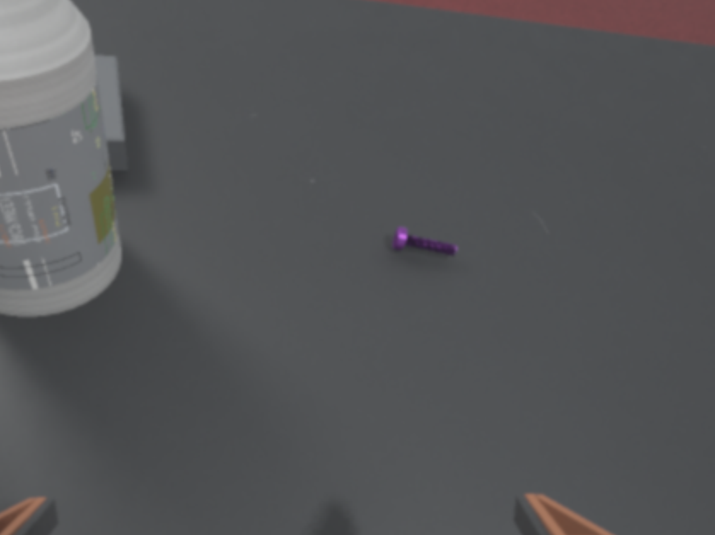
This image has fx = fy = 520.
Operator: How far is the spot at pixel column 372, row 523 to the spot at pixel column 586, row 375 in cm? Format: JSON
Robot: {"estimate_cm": 12.3}
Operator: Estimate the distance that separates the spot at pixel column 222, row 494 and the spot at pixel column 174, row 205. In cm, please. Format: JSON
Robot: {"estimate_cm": 14.3}
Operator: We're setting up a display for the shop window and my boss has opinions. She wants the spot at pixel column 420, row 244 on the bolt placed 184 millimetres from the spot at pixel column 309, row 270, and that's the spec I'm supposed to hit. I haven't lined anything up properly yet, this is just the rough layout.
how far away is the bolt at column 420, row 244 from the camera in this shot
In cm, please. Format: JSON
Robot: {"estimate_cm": 25.9}
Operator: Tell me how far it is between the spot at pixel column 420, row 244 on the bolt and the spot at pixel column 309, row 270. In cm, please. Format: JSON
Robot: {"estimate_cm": 5.8}
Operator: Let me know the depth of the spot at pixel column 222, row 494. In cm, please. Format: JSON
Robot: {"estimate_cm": 15.7}
